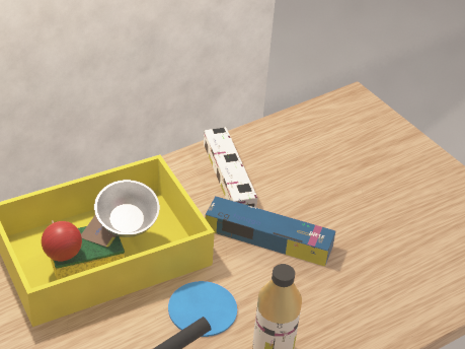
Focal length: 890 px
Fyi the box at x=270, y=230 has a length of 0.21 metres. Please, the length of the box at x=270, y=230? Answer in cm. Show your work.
Real size = 21.0 cm (your figure)
Answer: 21.0 cm
